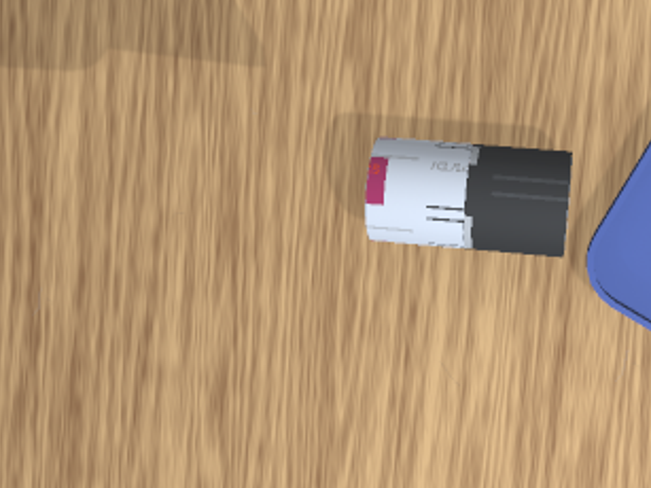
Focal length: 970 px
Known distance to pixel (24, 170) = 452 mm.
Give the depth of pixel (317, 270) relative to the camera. 424 mm.
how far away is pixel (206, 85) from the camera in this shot It's 426 mm away.
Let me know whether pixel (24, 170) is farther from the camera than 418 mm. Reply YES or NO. YES
